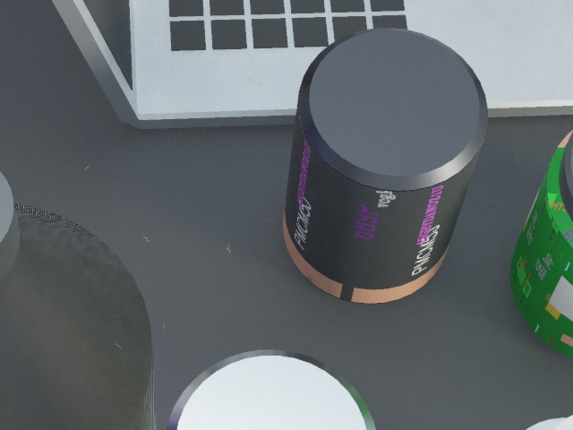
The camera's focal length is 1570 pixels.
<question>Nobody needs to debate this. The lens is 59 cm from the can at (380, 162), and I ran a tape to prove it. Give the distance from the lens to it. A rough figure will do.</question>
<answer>59 cm</answer>
